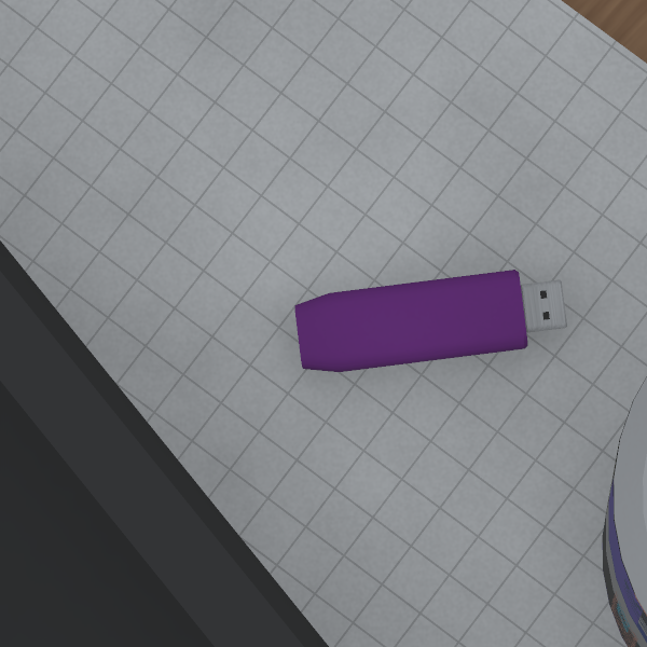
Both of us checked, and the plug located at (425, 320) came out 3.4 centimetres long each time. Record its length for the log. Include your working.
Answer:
True span ≈ 3.4 cm (as stated)
So the length is 3.4 cm.
